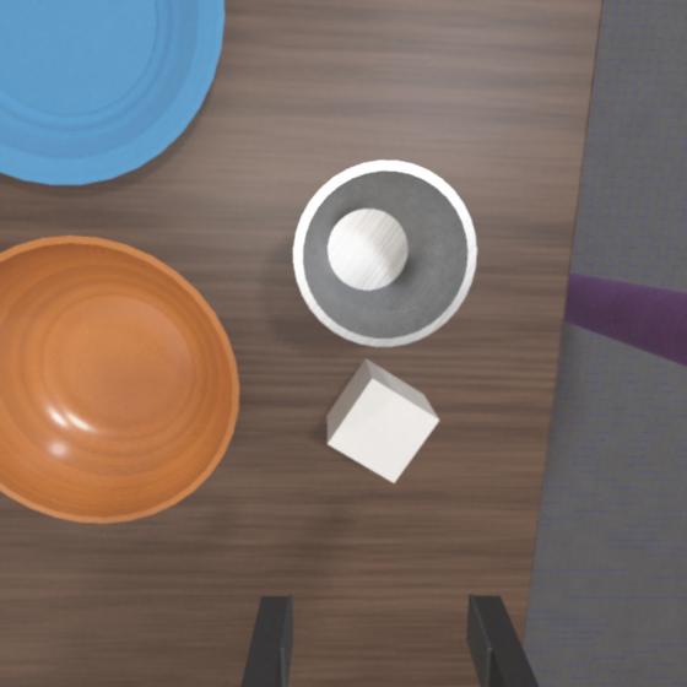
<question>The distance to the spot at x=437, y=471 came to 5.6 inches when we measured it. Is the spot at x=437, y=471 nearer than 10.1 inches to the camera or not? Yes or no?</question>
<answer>Yes.</answer>
